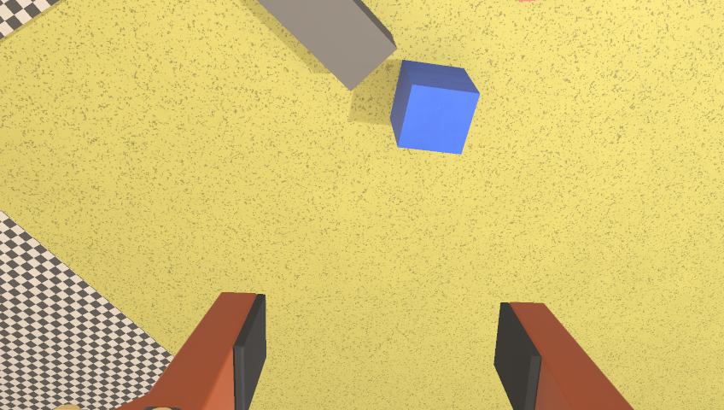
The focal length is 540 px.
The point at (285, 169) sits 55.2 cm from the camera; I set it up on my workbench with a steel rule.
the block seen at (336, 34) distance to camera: 43.5 cm
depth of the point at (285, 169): 55.2 cm
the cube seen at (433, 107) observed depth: 45.9 cm
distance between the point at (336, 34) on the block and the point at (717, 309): 64.8 cm
